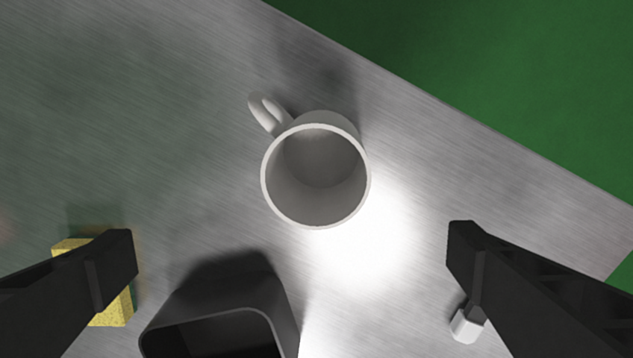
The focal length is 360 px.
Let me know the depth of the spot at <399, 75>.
96.5 cm

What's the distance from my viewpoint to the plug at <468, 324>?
34.4 cm

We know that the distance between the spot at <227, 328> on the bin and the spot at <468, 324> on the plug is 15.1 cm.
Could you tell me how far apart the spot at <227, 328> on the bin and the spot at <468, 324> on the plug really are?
15.1 cm

